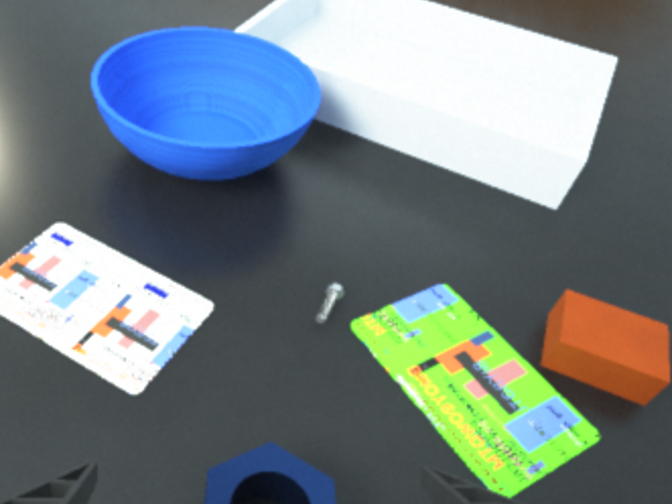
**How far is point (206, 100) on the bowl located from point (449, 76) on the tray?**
approx. 17 centimeters

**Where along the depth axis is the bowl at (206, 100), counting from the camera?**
approx. 34 centimeters

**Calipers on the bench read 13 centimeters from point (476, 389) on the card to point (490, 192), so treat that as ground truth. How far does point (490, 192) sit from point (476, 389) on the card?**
13 centimeters

